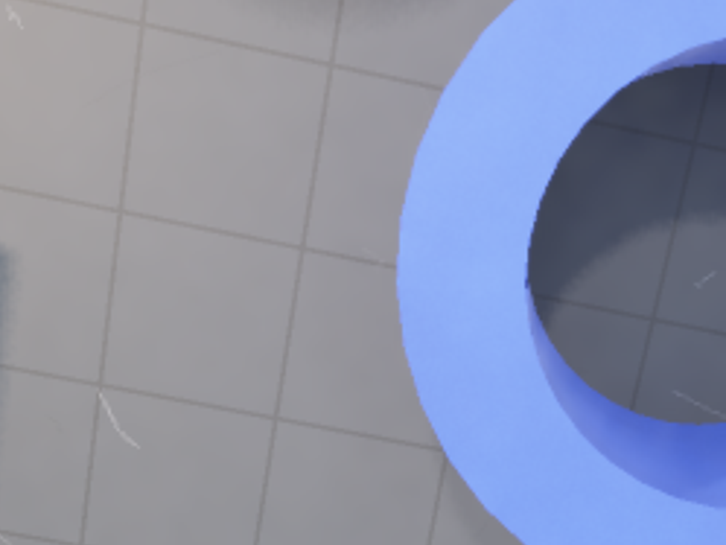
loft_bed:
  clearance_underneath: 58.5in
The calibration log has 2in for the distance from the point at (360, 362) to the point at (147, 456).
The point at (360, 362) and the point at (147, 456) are 2in apart.
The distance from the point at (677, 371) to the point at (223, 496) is 4in.
